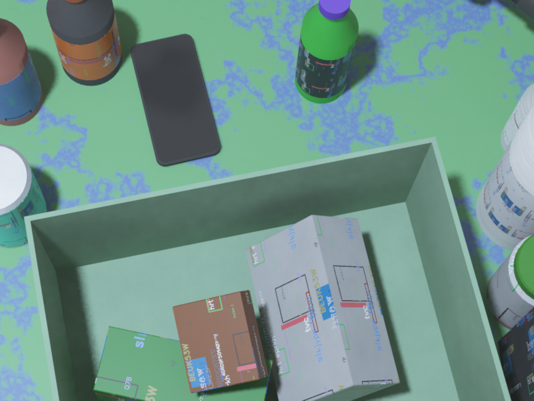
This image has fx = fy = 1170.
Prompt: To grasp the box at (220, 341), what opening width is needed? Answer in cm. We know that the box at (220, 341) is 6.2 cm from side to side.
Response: I'll go with the given 6.2 cm.

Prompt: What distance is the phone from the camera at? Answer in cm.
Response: The depth is 109.6 cm.

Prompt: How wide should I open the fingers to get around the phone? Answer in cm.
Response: 6 cm wide.

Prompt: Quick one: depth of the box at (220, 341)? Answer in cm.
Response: The camera is 90.5 cm from the box at (220, 341).

